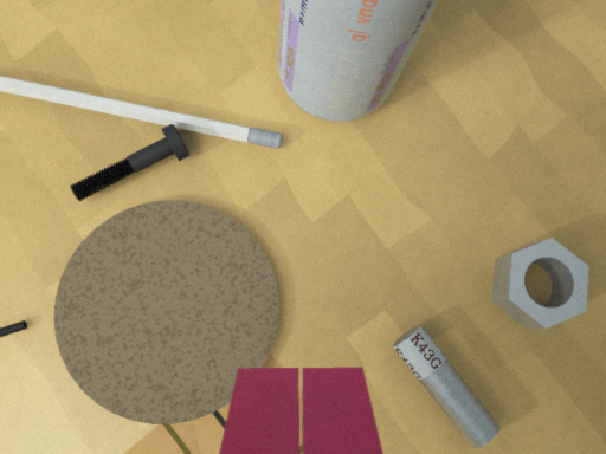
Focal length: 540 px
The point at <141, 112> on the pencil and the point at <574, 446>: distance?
about 22.8 centimetres
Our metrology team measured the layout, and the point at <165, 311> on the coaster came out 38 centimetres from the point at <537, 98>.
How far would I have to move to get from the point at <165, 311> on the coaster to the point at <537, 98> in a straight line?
38 centimetres
